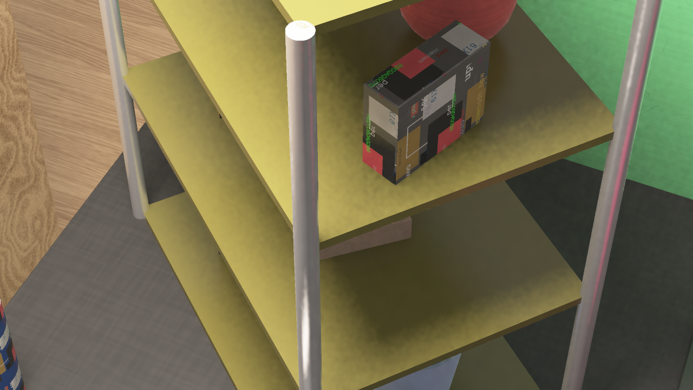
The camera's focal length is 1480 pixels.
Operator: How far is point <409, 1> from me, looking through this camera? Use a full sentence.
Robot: Point <409, 1> has a depth from the camera of 799 mm.
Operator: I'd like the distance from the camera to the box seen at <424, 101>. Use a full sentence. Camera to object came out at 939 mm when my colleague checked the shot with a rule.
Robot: The box seen at <424, 101> has a depth from the camera of 939 mm.
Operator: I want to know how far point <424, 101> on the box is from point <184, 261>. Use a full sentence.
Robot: Between point <424, 101> on the box and point <184, 261>, the distance is 522 mm.
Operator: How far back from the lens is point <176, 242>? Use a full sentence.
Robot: Measured from the camera, point <176, 242> is 1420 mm away.
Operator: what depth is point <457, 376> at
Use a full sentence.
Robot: Measured from the camera, point <457, 376> is 1318 mm away.
